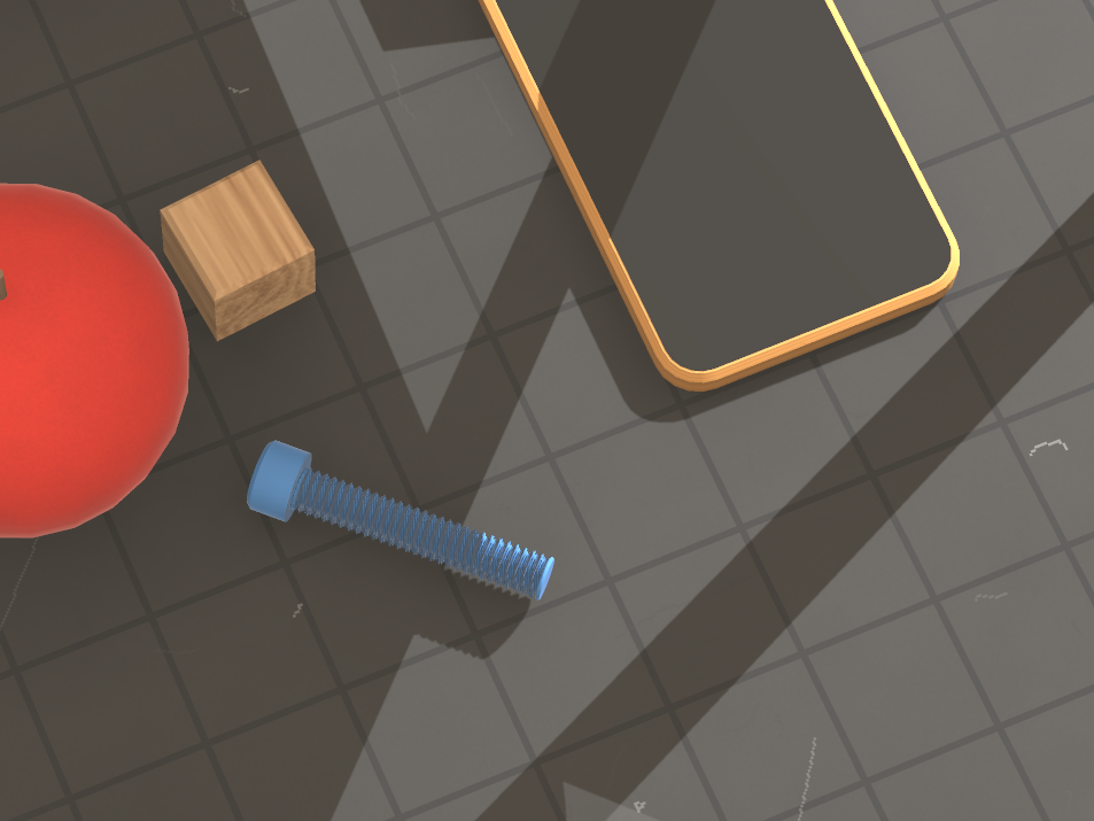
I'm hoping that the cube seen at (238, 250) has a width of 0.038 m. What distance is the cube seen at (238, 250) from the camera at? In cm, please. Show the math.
Physical size ≈ 2.8 cm
Edges: (180, 279), (296, 220)
Size in the image = √((296 - 180)² + (279 - 220)²) = 130 px
Focal length ≈ 4750 px
Distance from the camera = focal length × physical size / size in the image = 4750 × 2.8 / 130 = 102.3 cm
